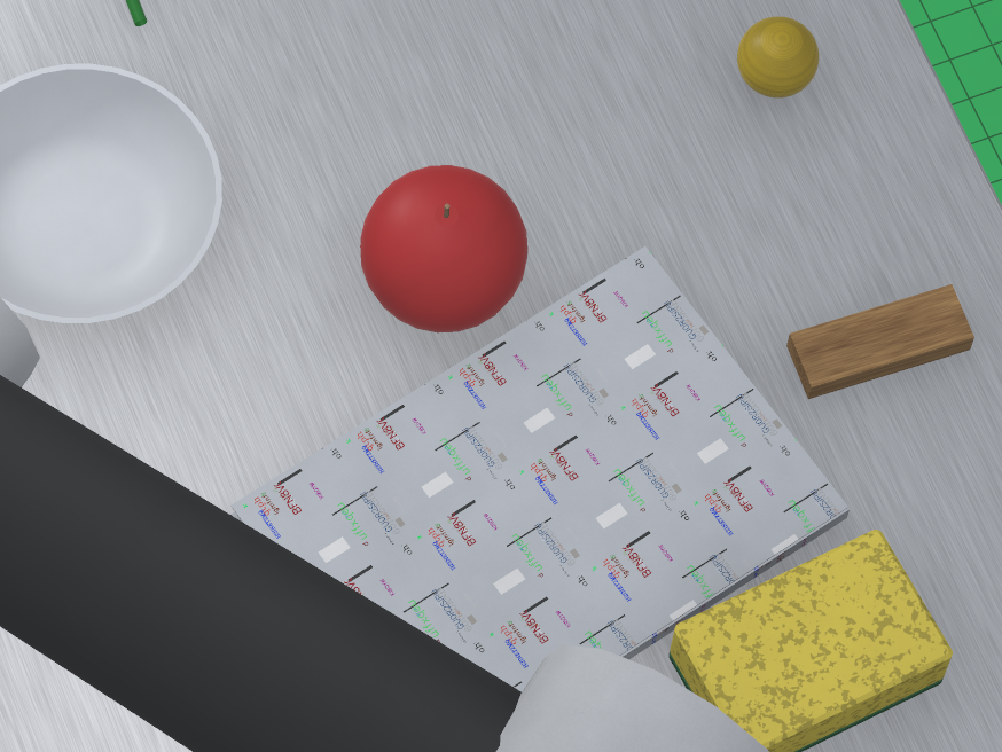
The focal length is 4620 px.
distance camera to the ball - 2.23 m
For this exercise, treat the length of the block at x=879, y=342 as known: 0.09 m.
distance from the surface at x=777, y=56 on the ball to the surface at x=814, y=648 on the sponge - 0.32 m
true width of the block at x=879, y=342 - 0.03 m
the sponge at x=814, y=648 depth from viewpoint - 2.21 m
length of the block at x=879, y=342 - 0.09 m
